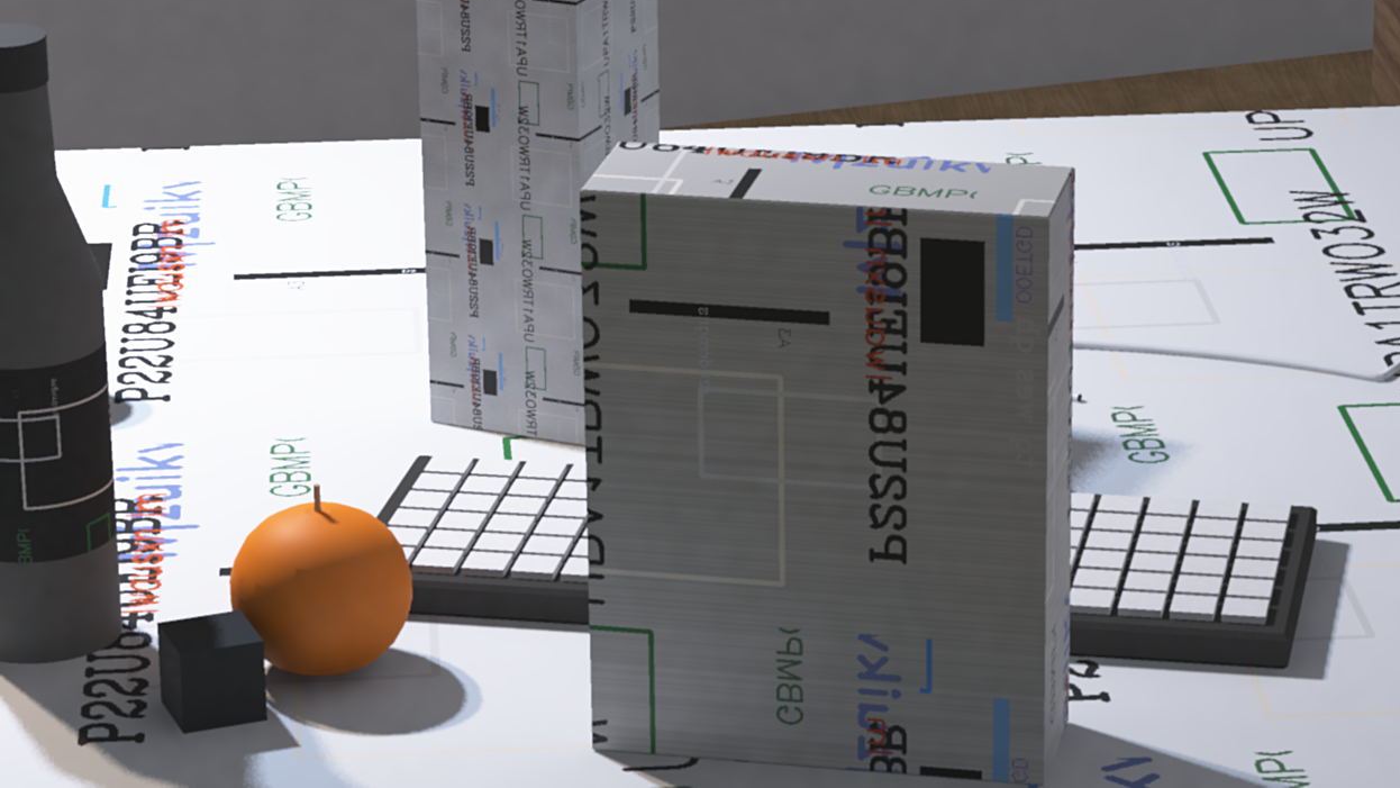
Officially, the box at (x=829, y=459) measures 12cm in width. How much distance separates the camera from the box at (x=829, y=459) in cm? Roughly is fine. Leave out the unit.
125
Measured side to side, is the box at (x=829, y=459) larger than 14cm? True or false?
false
